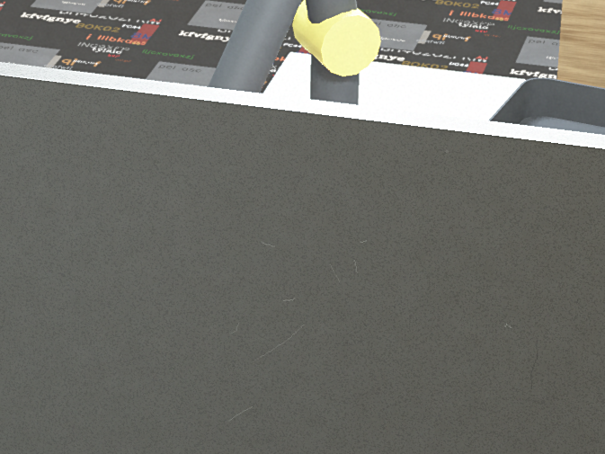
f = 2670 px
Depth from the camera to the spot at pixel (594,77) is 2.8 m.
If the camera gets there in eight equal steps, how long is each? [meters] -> 0.35
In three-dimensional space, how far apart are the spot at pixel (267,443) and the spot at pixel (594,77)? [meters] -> 1.56
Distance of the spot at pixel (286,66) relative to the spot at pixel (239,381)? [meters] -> 0.68
